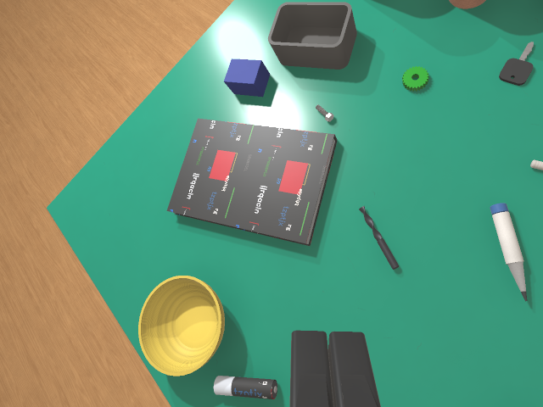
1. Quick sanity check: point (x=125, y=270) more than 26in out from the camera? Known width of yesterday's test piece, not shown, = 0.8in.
no
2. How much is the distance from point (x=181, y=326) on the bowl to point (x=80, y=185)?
10.8in
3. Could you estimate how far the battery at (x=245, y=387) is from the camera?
15in
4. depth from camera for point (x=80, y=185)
22.3in
